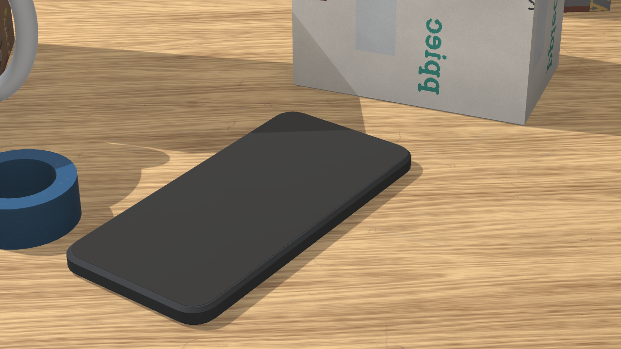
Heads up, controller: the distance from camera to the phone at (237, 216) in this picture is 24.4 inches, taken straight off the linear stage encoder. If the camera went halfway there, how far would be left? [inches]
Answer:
12.2 inches
